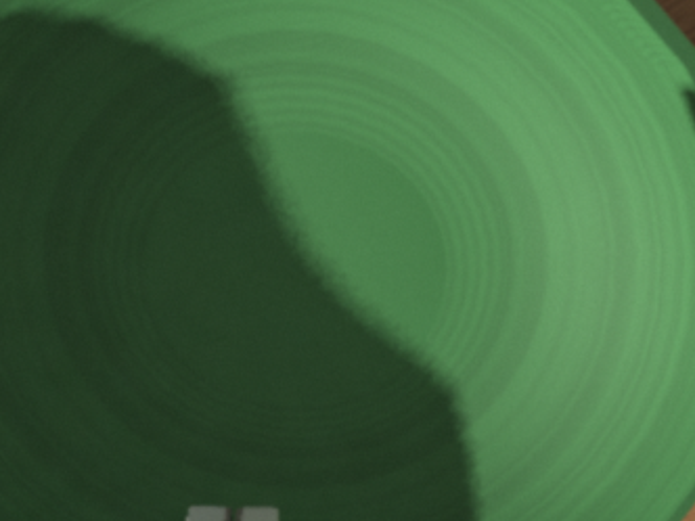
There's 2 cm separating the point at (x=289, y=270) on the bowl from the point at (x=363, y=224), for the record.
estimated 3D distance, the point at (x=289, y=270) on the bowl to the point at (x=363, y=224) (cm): 2
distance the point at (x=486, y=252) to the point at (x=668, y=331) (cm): 4.2
